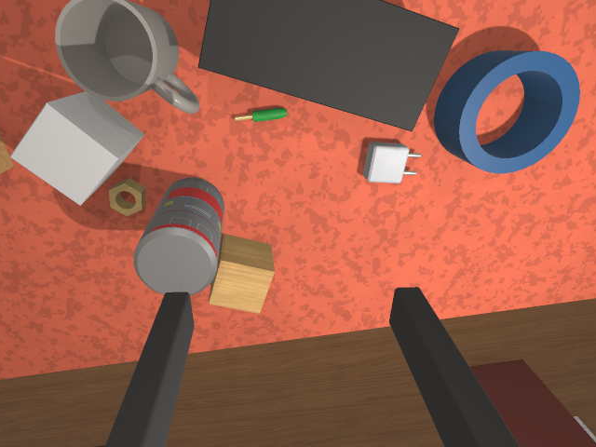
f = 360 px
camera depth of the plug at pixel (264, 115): 340 millimeters
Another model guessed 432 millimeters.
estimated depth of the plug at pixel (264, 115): 340 millimeters
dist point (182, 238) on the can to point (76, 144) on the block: 108 millimeters
